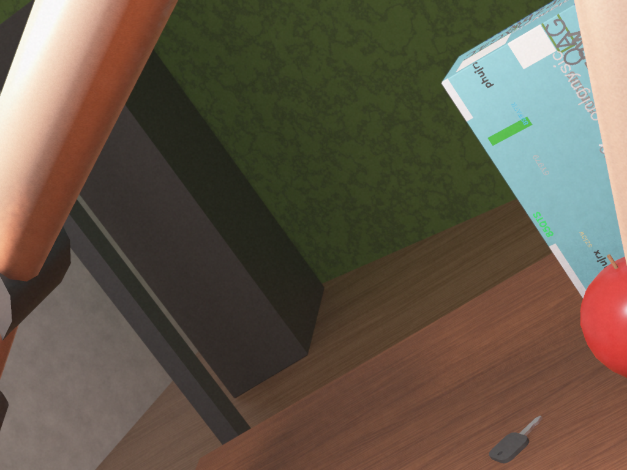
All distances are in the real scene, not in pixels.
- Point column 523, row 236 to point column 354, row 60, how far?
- 83.1 centimeters
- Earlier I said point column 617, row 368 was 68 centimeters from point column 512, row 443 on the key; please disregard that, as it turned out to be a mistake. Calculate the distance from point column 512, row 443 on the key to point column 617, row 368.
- 9.7 centimeters
